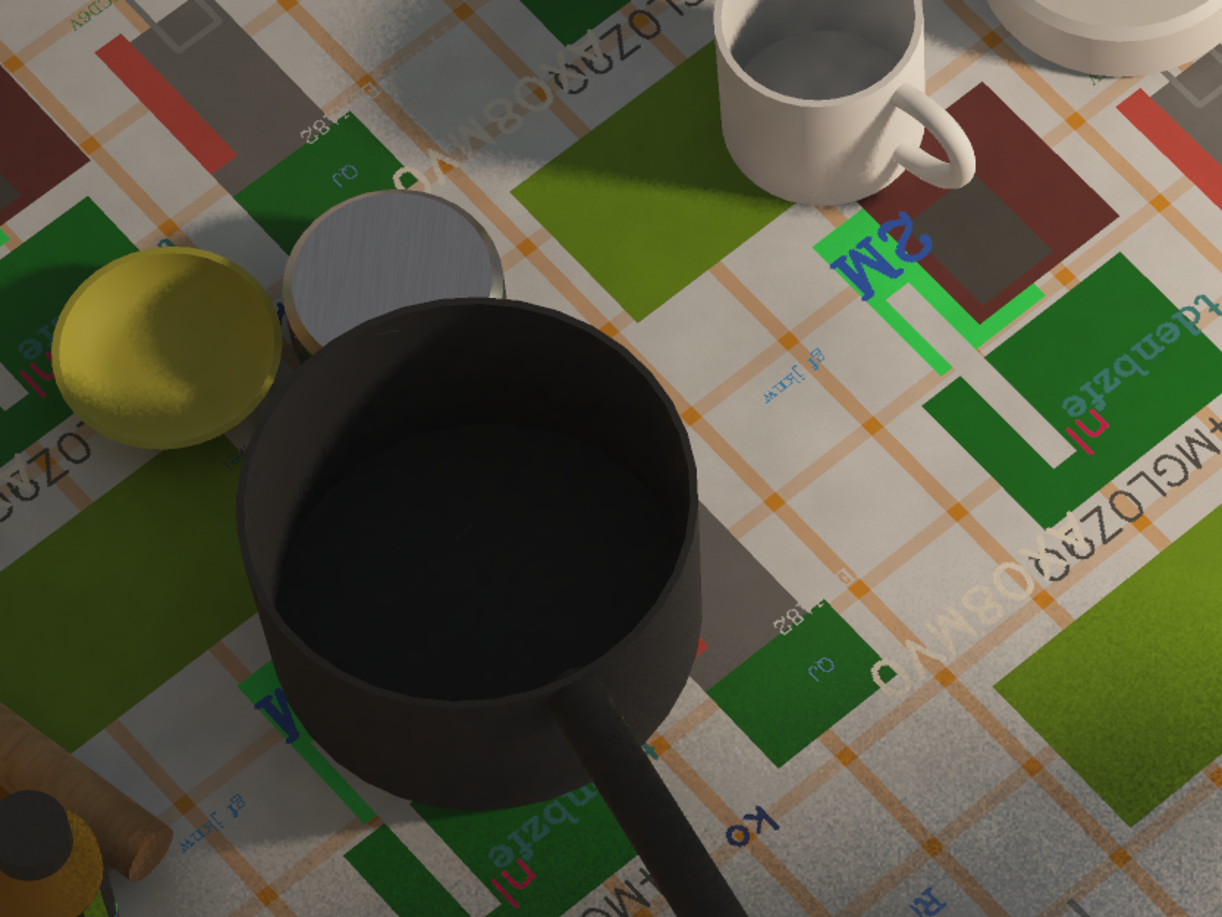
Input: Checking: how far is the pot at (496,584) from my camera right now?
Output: 2.53 m.
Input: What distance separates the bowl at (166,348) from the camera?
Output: 2.57 m.
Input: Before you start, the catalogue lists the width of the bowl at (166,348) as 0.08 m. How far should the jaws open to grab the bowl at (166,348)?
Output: 0.08 m.
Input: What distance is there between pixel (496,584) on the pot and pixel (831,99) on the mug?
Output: 0.23 m.
